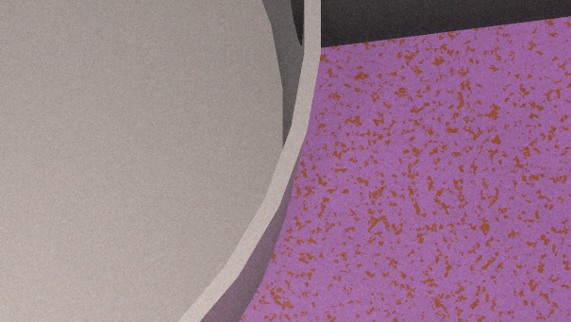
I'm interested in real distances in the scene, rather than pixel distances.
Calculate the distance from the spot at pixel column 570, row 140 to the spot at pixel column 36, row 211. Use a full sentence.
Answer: Measured point to point, the spot at pixel column 570, row 140 and the spot at pixel column 36, row 211 are 11.6 cm apart.
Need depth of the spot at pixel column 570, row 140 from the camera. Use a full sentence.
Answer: The camera sees the spot at pixel column 570, row 140 at a depth of 62.7 cm.
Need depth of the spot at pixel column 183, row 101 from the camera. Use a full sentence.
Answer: Relative to the camera, the spot at pixel column 183, row 101 sits at a depth of 62.3 cm.
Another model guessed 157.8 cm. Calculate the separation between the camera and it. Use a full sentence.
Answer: The depth of the spot at pixel column 183, row 101 is 62.3 cm.
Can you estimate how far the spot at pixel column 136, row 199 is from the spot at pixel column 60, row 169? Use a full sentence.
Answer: As the crow flies, the spot at pixel column 60, row 169 to the spot at pixel column 136, row 199 is 1.7 cm.
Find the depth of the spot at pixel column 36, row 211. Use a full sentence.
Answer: Relative to the camera, the spot at pixel column 36, row 211 sits at a depth of 61.8 cm.
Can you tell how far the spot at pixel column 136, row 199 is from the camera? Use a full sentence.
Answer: The camera is separated from the spot at pixel column 136, row 199 by 61.9 cm.
